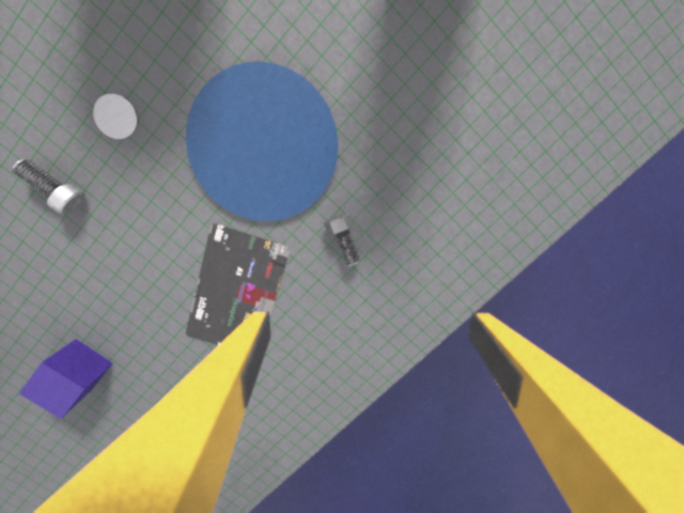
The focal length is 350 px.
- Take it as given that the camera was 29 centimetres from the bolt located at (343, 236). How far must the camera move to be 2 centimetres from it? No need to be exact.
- Going by the figure you gave, it's 27 centimetres.
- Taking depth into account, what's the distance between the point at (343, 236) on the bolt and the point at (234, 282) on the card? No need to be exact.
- It comes to 11 centimetres.
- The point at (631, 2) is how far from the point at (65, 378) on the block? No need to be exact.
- It comes to 53 centimetres.
